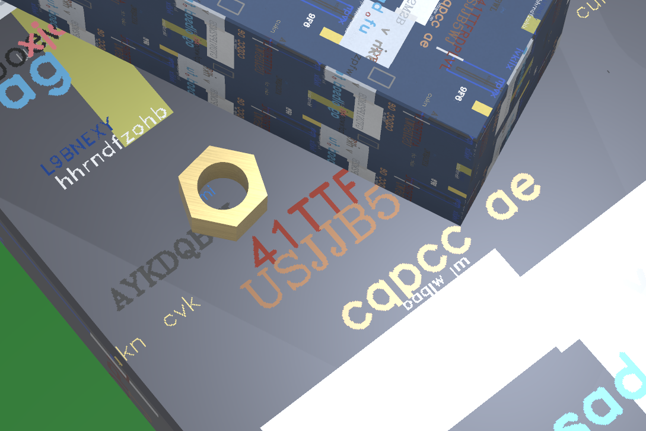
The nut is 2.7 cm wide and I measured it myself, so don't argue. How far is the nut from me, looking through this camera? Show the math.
Actual size ~ 2.7 cm (given)
Edge pixels: (184, 206), (261, 180)
Apparent size = sqrt((261 - 184)**2 + (206 - 180)**2) = 81 px
Focal length ~ 2890 px
Depth = focal length * actual size / apparent size = 2890 * 2.7 / 81 = 96.3 cm
